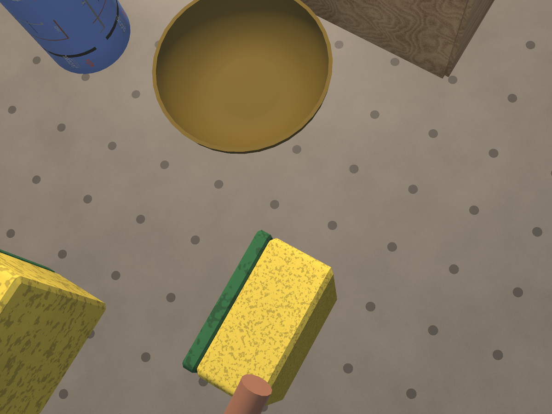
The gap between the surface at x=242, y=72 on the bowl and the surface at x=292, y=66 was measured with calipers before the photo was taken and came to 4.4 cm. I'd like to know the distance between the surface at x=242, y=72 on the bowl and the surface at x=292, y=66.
4.4 cm
